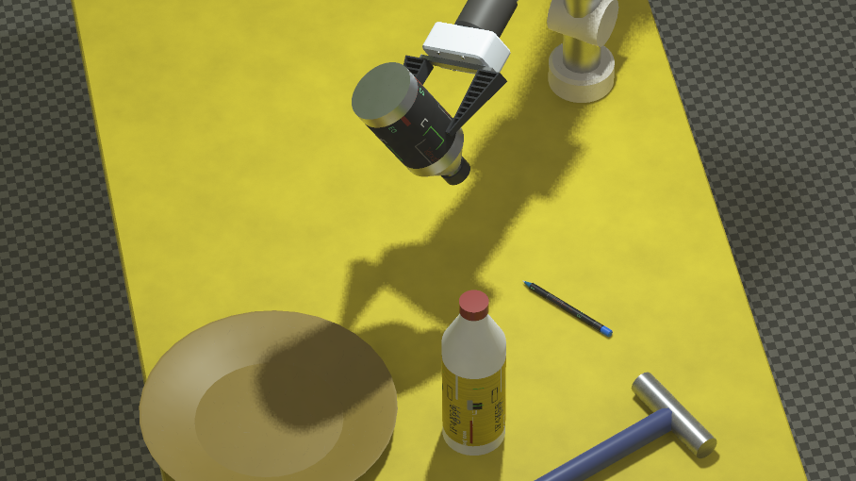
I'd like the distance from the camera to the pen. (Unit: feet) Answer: 14
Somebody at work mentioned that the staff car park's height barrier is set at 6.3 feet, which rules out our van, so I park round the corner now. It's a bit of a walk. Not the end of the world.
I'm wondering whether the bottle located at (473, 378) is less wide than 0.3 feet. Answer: yes
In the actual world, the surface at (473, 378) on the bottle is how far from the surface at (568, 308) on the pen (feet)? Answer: 0.8
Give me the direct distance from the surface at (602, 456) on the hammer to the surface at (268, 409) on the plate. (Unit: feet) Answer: 1.2
